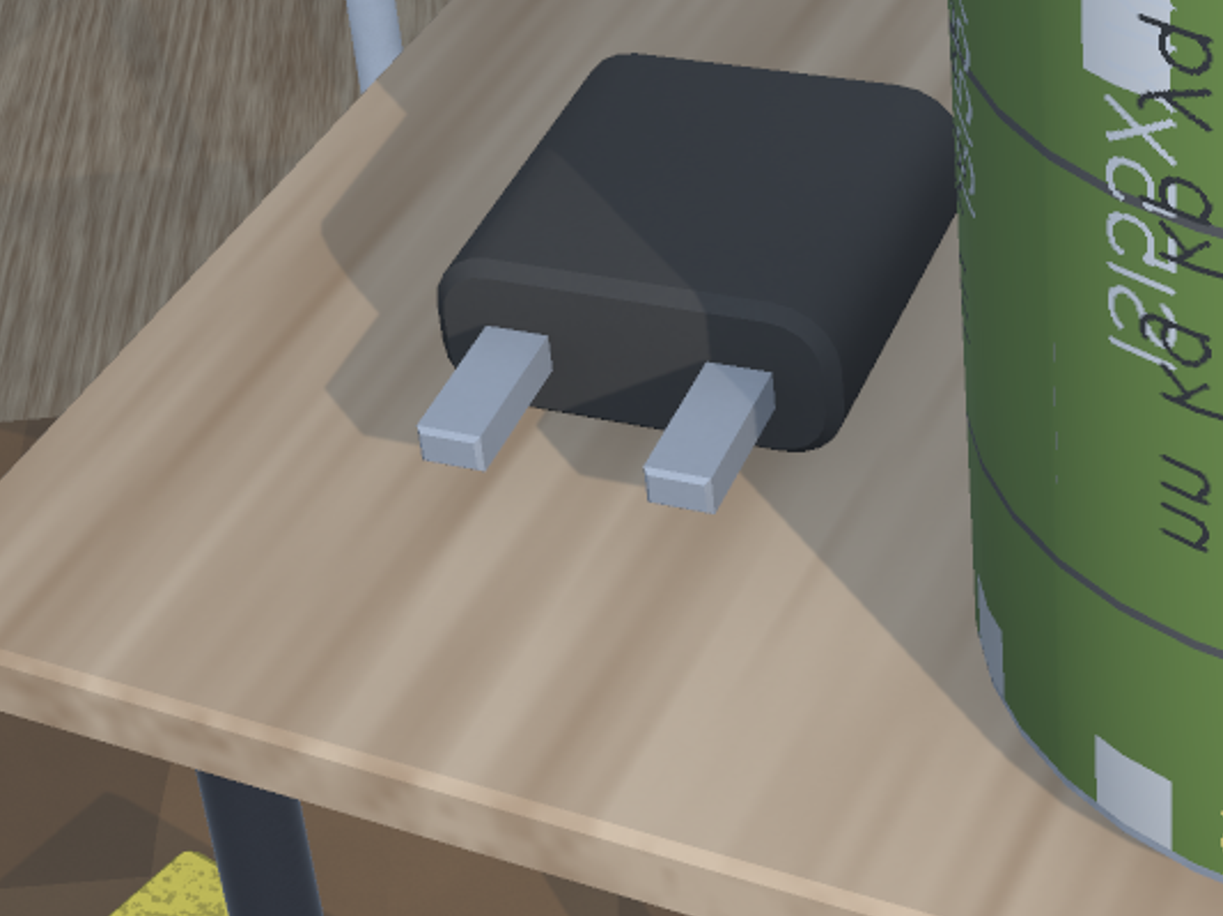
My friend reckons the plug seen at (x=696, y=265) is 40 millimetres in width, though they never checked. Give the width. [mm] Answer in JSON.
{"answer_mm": 41}
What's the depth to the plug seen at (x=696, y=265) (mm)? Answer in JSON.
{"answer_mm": 292}
